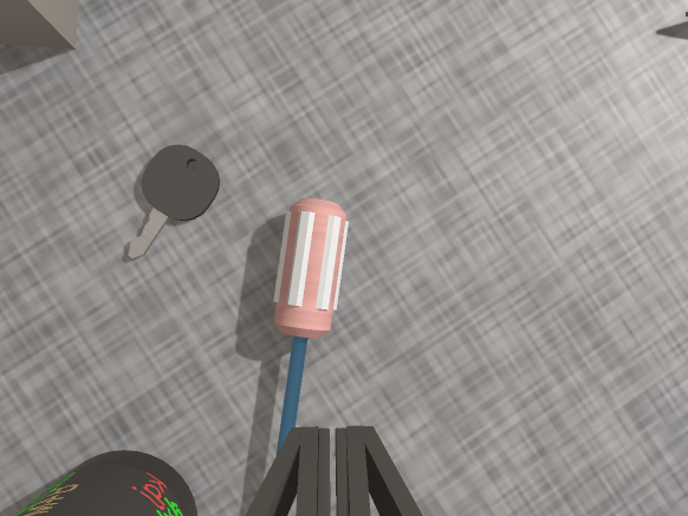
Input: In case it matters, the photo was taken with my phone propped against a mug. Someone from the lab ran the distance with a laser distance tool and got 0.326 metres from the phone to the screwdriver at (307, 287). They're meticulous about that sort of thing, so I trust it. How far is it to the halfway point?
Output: 0.163 metres
